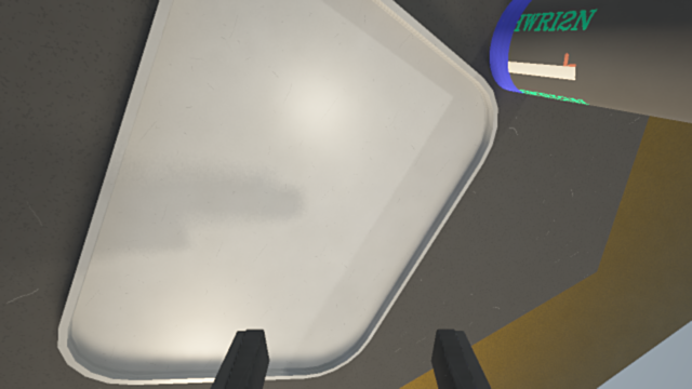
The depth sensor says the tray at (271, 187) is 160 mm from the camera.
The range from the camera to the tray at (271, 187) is 160 mm.
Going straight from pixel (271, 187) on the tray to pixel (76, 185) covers 82 mm.
